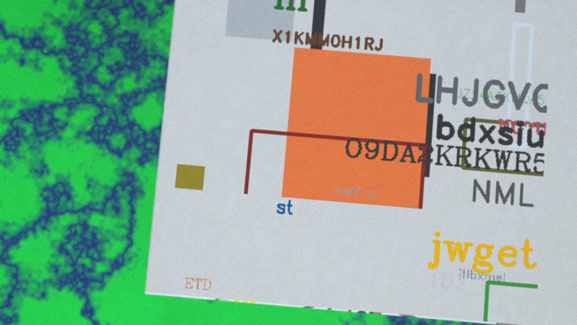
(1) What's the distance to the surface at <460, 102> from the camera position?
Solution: Approximately 345 mm.
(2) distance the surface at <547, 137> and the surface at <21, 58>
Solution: Approximately 264 mm.
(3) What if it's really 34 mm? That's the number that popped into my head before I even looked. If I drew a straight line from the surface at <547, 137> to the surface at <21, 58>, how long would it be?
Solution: Approximately 264 mm.
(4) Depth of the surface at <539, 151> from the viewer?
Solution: Approximately 343 mm.
